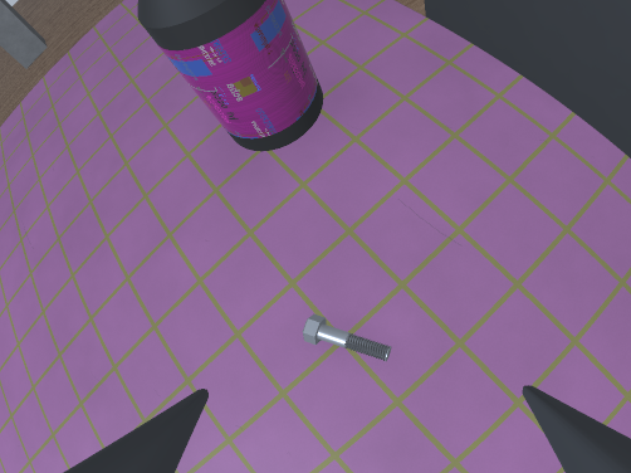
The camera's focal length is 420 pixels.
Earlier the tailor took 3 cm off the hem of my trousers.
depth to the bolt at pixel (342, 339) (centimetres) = 19.5
